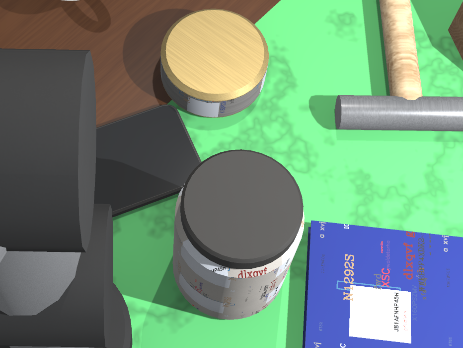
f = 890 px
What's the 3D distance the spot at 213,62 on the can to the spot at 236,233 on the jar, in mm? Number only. 193
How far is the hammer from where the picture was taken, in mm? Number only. 701
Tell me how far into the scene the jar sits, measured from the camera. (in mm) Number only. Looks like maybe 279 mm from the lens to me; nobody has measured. 537
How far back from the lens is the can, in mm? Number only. 691
